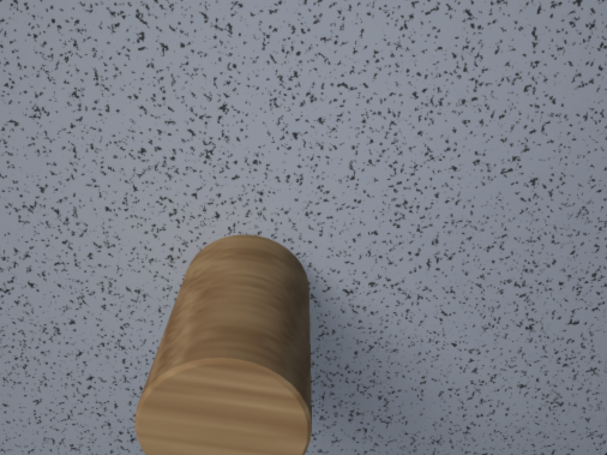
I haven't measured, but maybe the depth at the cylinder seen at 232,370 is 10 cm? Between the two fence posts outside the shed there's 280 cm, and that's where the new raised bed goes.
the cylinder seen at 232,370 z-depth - 9 cm.
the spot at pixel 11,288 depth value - 14 cm.
